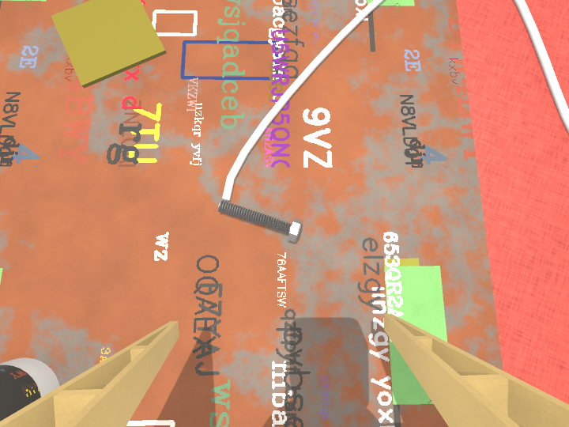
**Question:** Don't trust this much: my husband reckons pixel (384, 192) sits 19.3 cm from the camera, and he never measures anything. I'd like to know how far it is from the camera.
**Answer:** 20.8 cm

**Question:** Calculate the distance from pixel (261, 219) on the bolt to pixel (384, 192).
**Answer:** 8.4 cm

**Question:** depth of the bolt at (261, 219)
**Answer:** 19.3 cm

